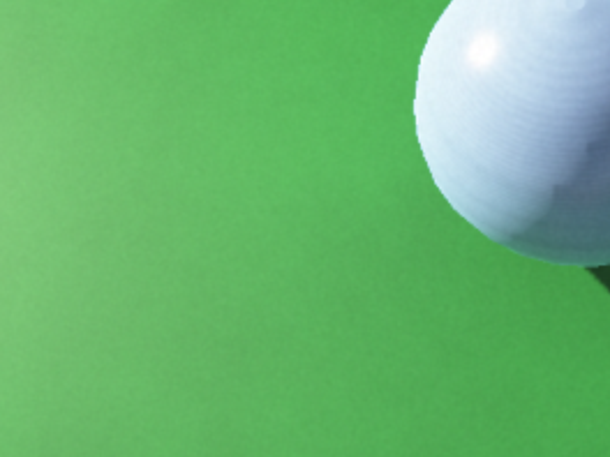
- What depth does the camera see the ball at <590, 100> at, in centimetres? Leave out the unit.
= 11.9
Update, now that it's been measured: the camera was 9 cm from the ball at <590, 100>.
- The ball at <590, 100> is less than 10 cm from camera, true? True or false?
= True
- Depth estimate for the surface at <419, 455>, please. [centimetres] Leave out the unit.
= 11.6
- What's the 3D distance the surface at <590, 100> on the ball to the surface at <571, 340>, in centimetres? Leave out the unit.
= 3.8
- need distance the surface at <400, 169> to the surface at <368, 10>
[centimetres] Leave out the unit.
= 3
